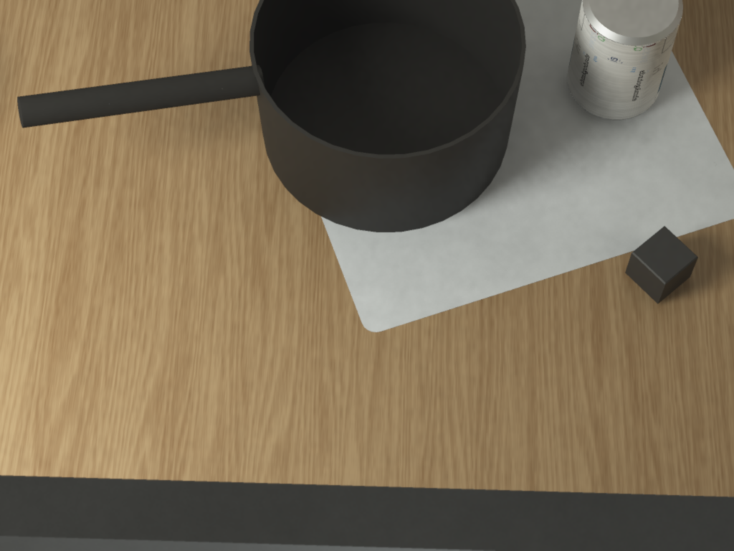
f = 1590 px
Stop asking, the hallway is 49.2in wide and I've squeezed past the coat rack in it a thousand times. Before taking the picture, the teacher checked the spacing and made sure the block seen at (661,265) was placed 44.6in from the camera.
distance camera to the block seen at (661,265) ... 44.6in
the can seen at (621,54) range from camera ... 45.1in
